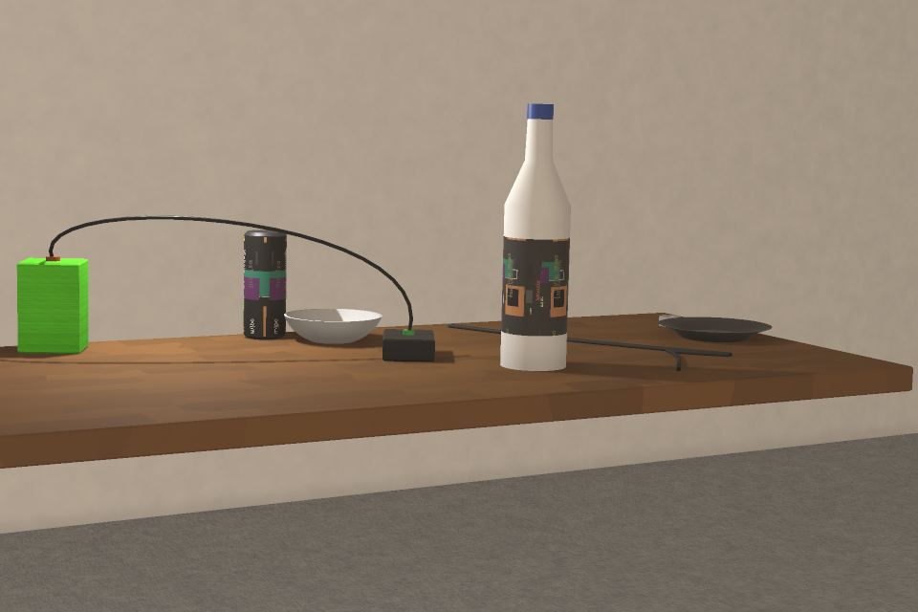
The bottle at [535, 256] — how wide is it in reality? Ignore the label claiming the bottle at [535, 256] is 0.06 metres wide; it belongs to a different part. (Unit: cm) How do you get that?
Depth ≈ 189.7 cm
Opposite edges: (504, 236), (569, 238)
Apparent size = √((569 − 504)² + (238 − 236)²) = 65 px
Focal length ≈ 1670 px
Real size = depth × apparent size / focal length = 189.7 × 65 / 1670 = 7.4 cm
